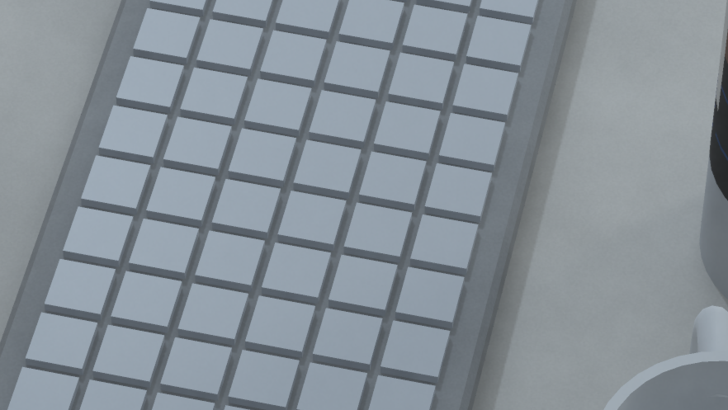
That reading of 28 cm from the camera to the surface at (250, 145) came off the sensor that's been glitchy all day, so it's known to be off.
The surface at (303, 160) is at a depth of 110.7 cm.
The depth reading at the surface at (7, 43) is 115.6 cm.
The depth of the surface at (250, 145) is 111 cm.
